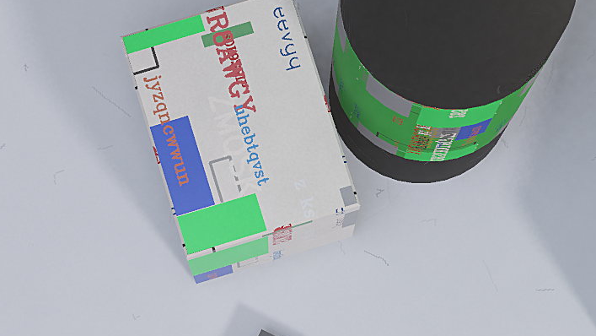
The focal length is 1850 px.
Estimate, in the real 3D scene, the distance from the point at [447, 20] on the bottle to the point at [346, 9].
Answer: 4.2 cm
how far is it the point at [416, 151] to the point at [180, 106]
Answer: 7.1 cm
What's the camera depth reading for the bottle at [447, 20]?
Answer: 44.4 cm
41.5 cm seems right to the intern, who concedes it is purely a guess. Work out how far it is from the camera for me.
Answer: 44.4 cm
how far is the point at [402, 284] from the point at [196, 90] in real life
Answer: 10.4 cm
